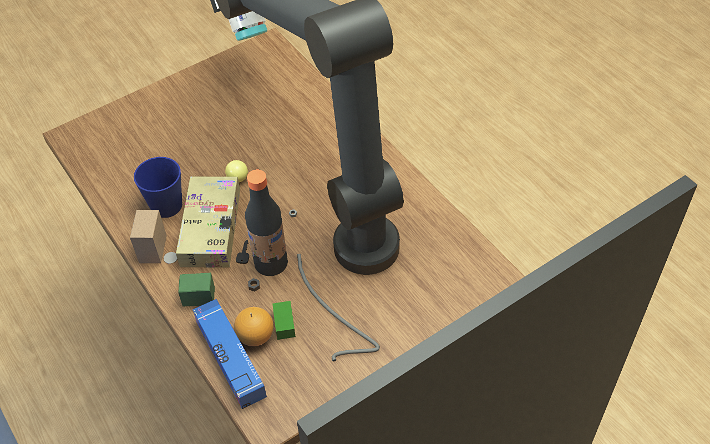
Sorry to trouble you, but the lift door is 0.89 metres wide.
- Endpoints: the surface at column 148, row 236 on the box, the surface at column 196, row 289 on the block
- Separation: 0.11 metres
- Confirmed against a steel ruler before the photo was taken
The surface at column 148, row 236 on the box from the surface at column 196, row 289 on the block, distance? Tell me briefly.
Straight line: 0.11 metres.
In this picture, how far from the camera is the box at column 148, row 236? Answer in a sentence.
The camera is 1.33 metres from the box at column 148, row 236.
